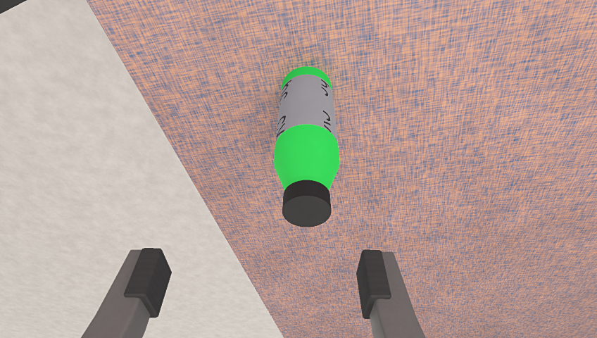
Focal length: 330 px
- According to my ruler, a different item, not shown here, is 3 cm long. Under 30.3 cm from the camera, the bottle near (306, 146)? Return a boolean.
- true
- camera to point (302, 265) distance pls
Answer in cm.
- 52 cm
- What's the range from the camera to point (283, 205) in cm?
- 20.1 cm
